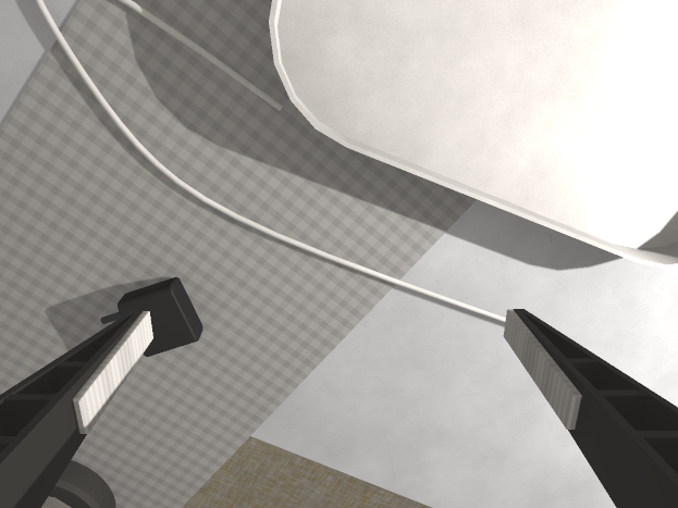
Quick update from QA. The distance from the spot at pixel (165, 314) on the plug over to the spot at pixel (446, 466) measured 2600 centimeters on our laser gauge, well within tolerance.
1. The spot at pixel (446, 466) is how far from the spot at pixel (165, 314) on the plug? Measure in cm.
It looks closer to 23.3 centimeters, so I'd double-check that 2600 centimeters.
